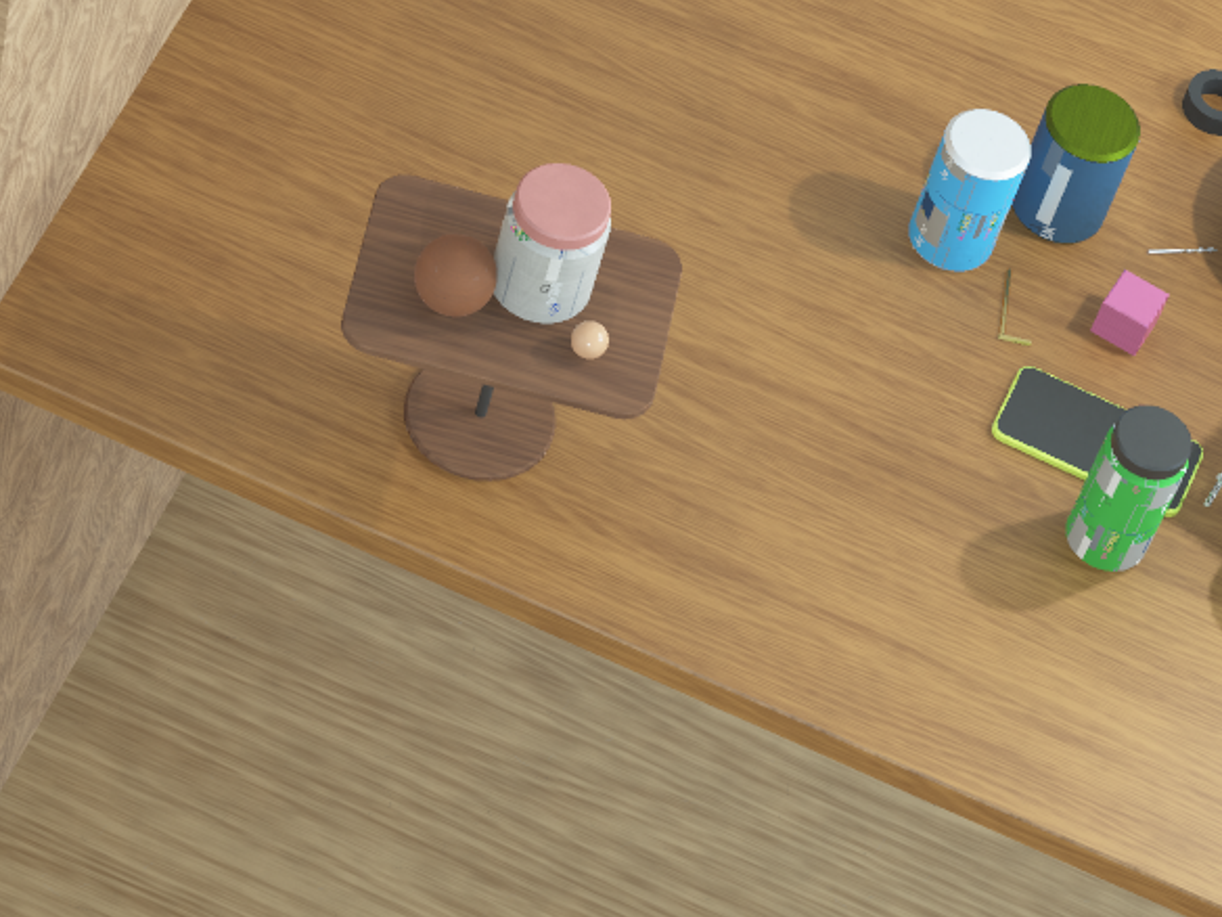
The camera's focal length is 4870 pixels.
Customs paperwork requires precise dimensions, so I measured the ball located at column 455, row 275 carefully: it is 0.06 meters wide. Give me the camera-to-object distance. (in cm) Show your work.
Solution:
Real size: about 6.0 cm (your figure)
Edges: (415, 275), (496, 275)
Size in pixels = 496 - 415 = 81 px
Depth = focal length * real size / size in pixels = 4870 * 6.0 / 81 = 360.7 cm
